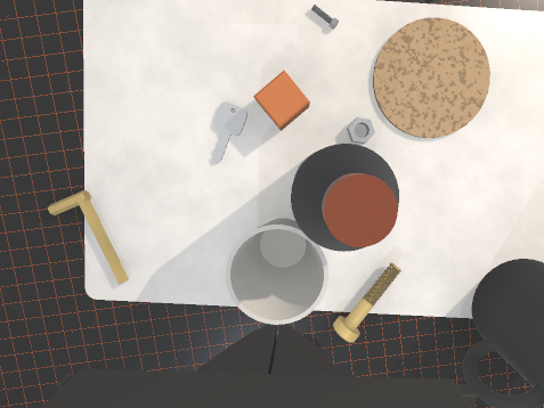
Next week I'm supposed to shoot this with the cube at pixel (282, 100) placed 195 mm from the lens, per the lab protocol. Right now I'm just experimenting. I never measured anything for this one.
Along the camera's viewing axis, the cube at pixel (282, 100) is 261 mm out.
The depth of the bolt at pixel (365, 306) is 289 mm.
